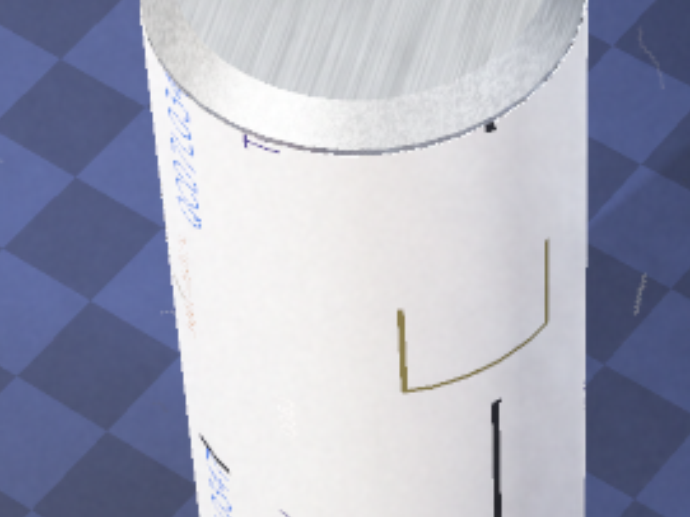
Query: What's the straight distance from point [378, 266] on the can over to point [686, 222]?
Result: roughly 15 cm
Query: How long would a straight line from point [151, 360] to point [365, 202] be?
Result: They're about 14.4 cm apart.
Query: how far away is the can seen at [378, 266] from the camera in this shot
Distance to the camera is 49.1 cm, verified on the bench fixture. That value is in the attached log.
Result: According to the information above, 49.1 cm.
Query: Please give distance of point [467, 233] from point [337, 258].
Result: It comes to 1.6 cm.
